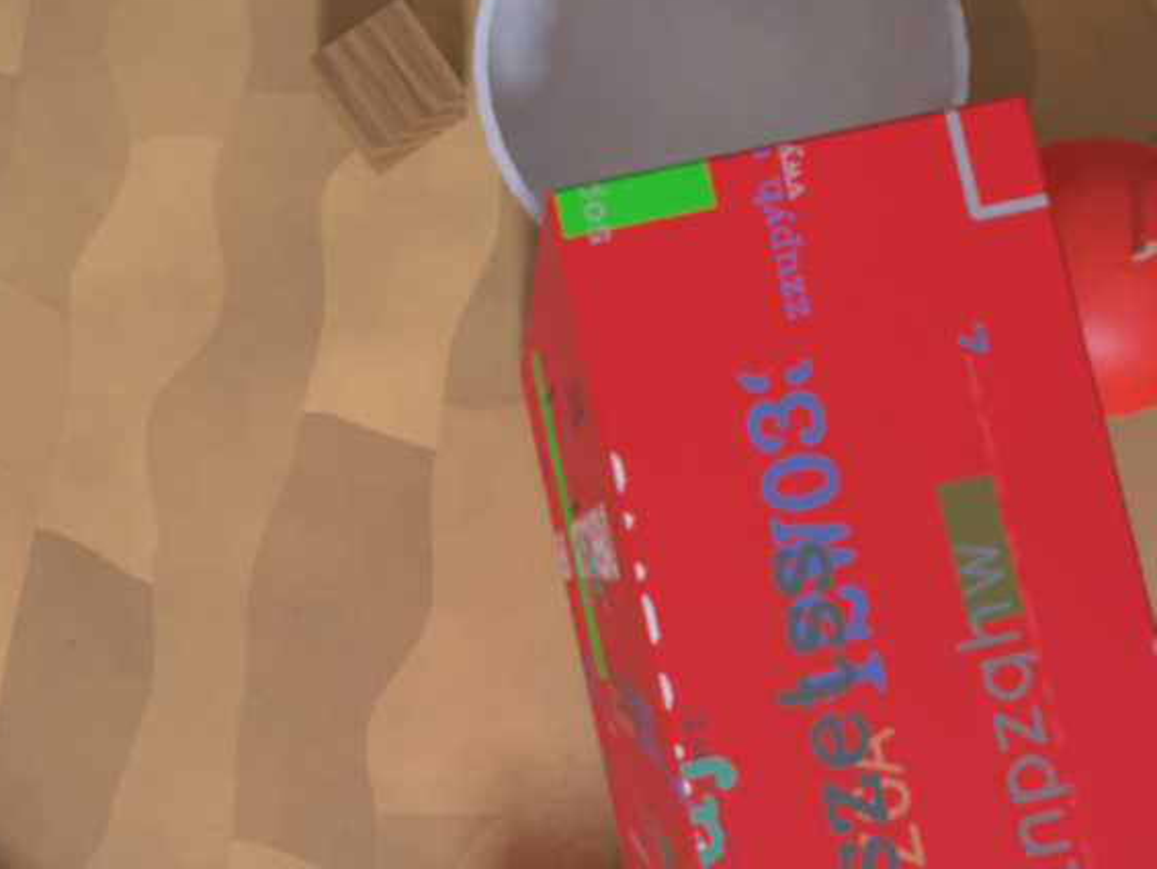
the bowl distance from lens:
46 cm
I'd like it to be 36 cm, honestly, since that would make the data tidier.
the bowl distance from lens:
46 cm
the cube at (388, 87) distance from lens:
43.5 cm
